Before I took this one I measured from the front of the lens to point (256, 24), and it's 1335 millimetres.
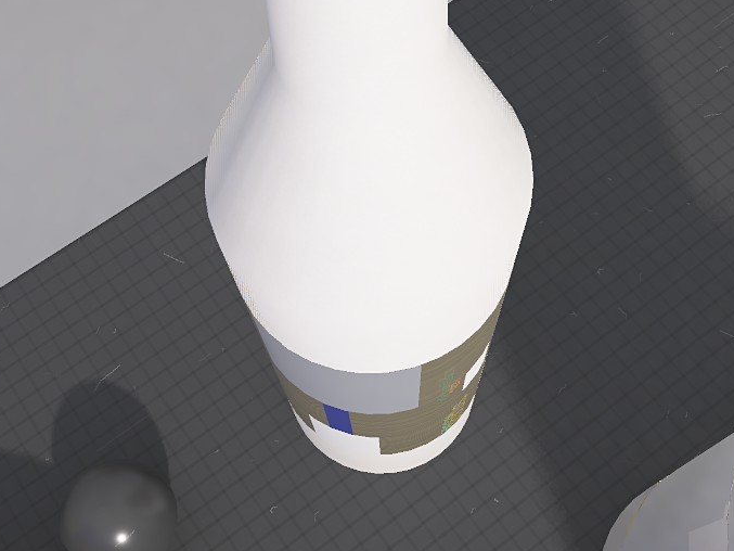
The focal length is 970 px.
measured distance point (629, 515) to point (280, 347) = 183 millimetres
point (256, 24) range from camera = 1335 millimetres
